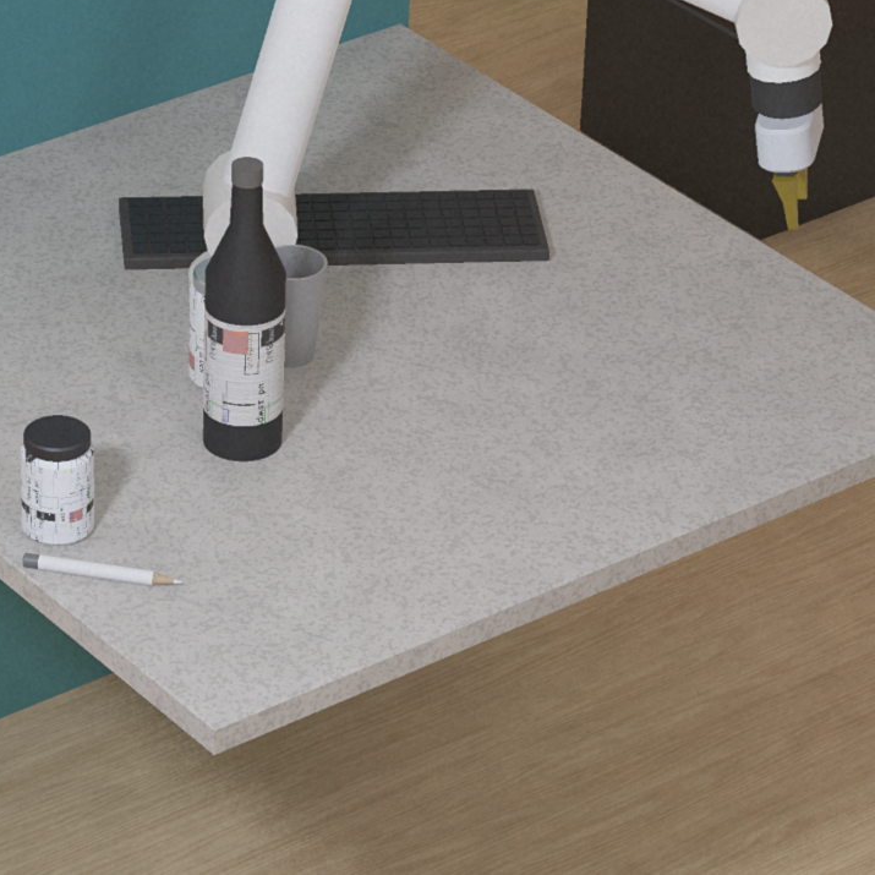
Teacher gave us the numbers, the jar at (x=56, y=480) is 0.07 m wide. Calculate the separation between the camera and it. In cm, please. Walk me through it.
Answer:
Real span ≈ 7.0 cm (as stated)
Opposite edges: (21, 480), (93, 480)
Apparent span = 93 - 21 = 72 px
Focal length ≈ 4590 px
Depth = focal length · real span / apparent span = 4590 · 7.0 / 72 = 446.2 cm
